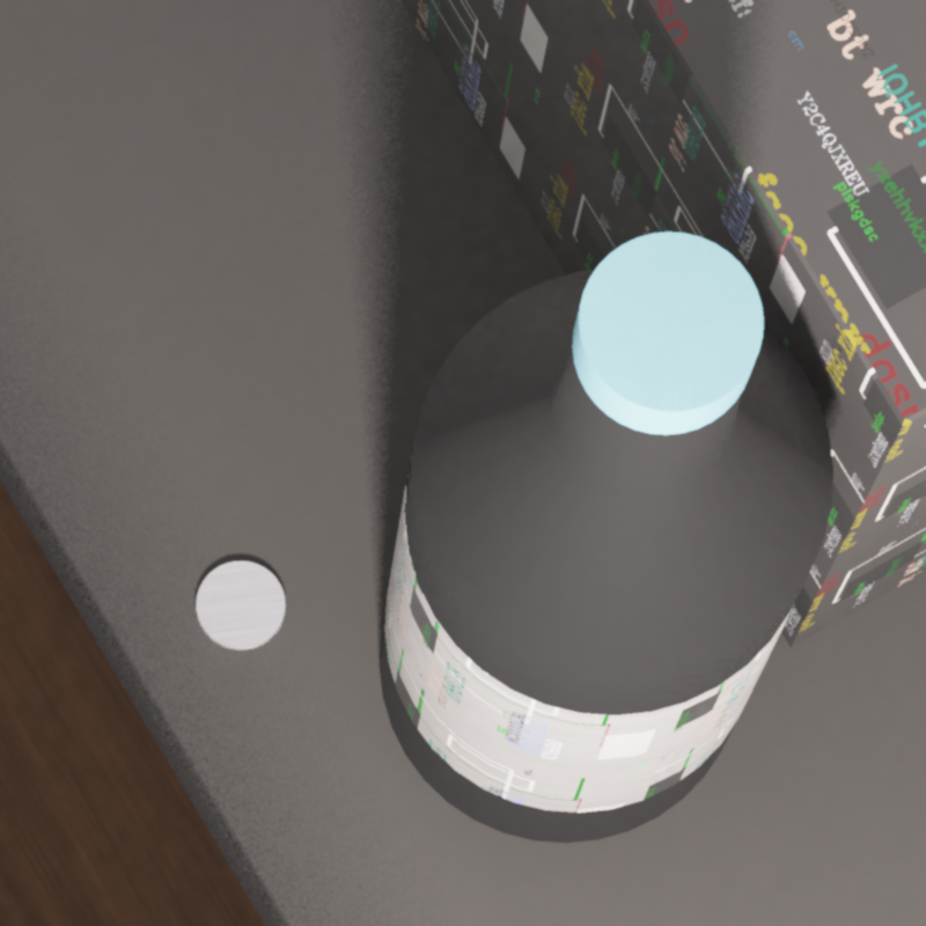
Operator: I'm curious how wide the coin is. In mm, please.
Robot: It measures about 19mm.
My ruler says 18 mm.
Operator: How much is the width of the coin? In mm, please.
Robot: 18mm wide.
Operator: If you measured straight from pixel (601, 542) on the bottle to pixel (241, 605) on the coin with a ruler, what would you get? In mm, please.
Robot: I get 225mm.
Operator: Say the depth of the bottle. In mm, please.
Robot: The camera is 1074mm from the bottle.
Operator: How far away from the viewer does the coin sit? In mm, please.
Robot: It's 1290mm away.
